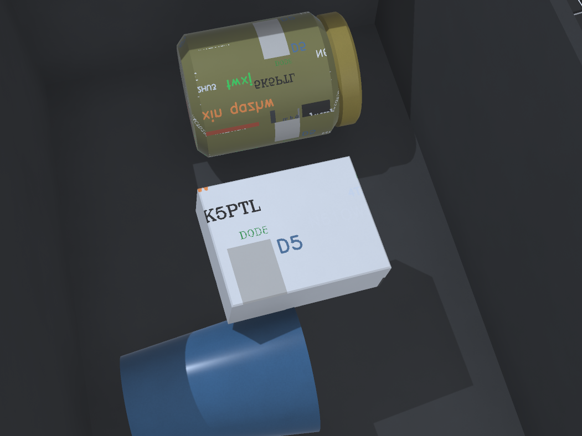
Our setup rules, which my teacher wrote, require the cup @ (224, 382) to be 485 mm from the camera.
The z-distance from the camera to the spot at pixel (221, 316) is 514 mm.
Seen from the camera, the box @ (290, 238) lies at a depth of 435 mm.
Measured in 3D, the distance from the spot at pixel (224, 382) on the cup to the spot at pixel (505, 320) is 168 mm.
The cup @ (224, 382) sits 426 mm from the camera.
